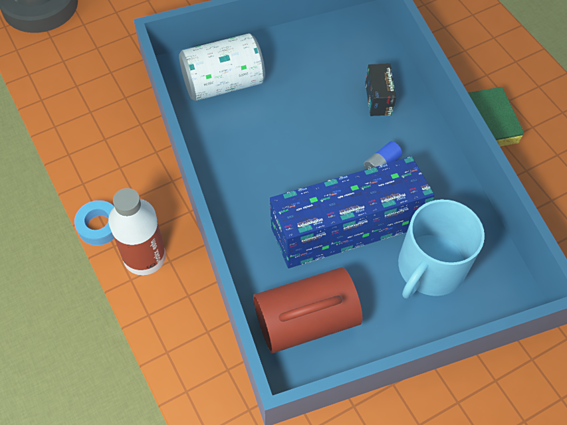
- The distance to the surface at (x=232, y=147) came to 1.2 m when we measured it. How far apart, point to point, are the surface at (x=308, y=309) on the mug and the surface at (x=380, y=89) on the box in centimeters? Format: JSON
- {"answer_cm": 43.3}
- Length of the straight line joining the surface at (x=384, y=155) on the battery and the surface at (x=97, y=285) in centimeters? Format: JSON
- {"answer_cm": 102.3}
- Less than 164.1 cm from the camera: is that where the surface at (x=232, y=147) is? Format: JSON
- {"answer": true}
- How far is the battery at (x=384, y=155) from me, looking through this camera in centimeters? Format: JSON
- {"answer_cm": 116.2}
